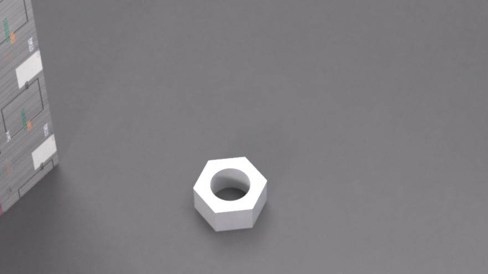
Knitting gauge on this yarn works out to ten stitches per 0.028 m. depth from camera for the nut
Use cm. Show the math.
True size ≈ 4.4 cm
Opposite edges: (194, 197), (266, 190)
Size in pixels = √((266 − 194)² + (197 − 190)²) = 72 px
Focal length ≈ 1500 px
Depth = focal length × true size ÷ size in pixels = 1500 × 4.4 ÷ 72 = 91.7 cm
